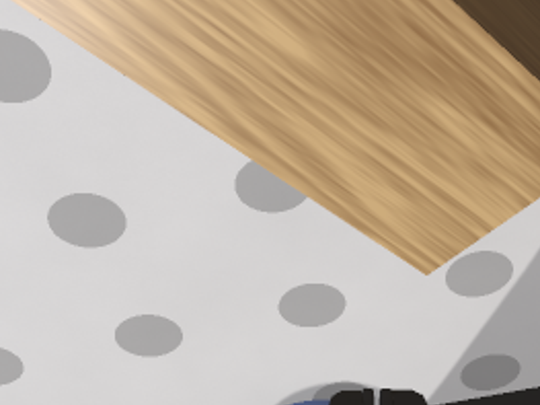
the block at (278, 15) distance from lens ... 7 in
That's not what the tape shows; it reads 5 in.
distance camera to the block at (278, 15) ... 5 in
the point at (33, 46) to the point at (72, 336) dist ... 3 in
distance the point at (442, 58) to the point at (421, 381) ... 5 in
